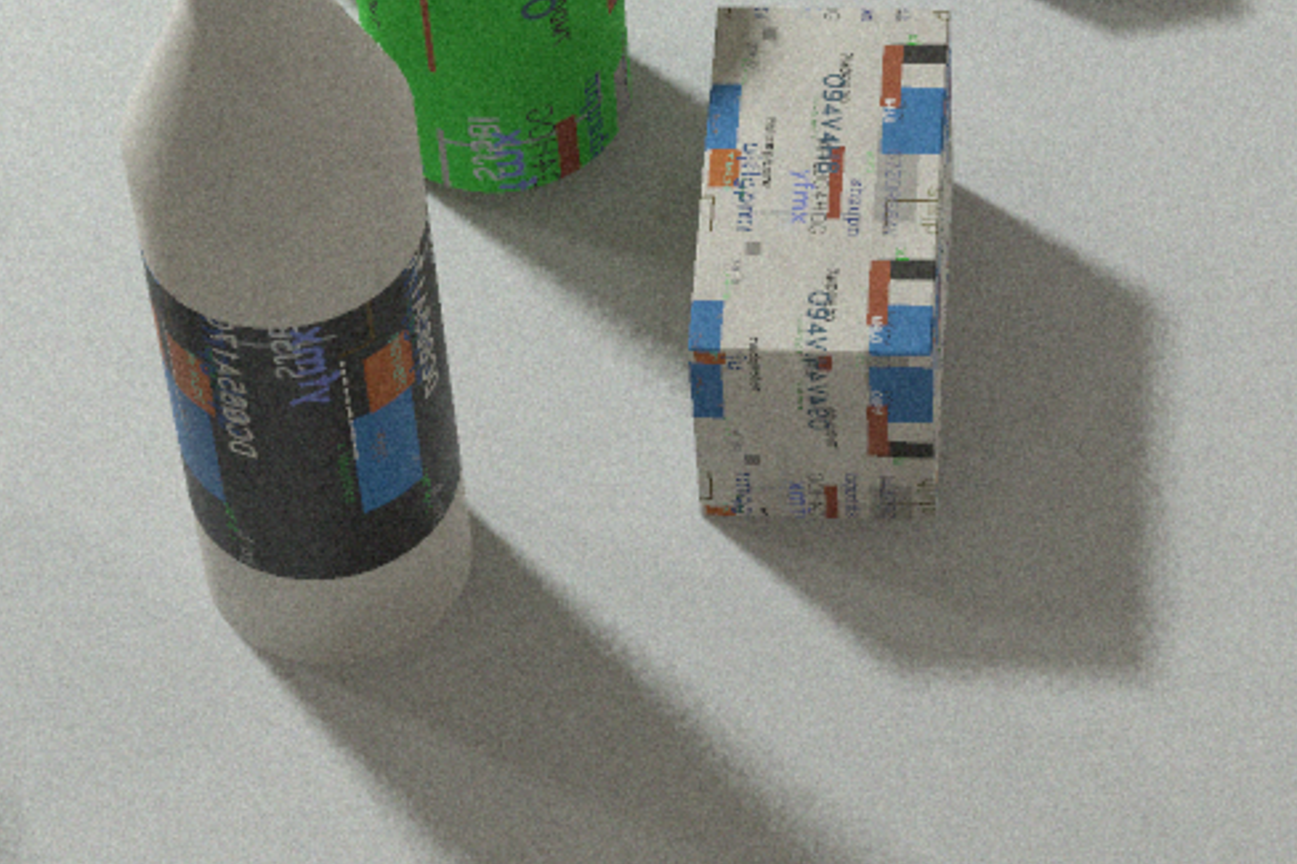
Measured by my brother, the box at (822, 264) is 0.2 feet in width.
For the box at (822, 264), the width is 0.2 feet.
